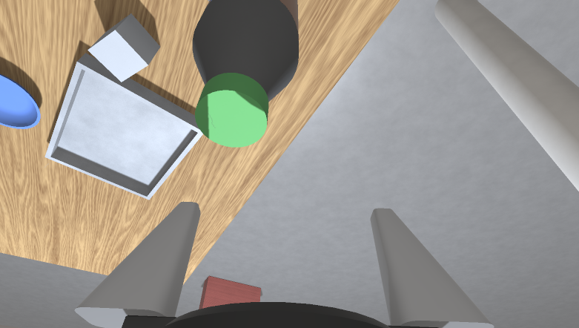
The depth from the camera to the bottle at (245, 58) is 13.4 cm.
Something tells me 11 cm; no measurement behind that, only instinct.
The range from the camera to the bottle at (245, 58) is 13.4 cm.
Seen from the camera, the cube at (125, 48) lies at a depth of 26 cm.
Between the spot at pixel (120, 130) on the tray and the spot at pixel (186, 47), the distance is 14.8 cm.
